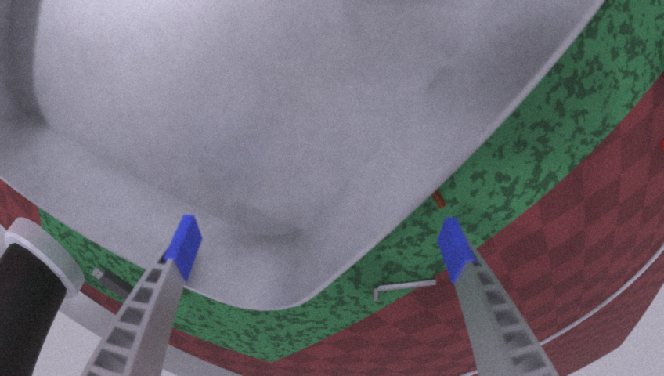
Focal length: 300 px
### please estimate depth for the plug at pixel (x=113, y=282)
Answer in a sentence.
The plug at pixel (x=113, y=282) sits about 178 mm away.

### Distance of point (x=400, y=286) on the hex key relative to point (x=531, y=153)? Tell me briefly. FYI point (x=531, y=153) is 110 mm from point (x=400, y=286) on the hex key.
110 mm, as you mentioned.

